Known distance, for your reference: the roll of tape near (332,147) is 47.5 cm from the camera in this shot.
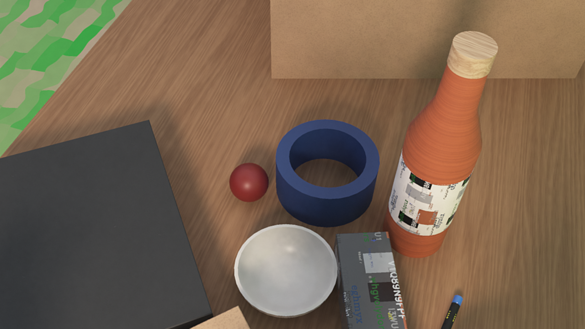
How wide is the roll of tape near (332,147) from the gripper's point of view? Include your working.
Distance from the camera: about 47.5 cm (your figure)
Edges: (276, 173), (377, 173)
Apparent size = 377 - 276 = 101 px
Focal length: about 560 px
Physical size = distance from the camera * apparent size / focal length = 47.5 * 101 / 560 = 8.6 cm
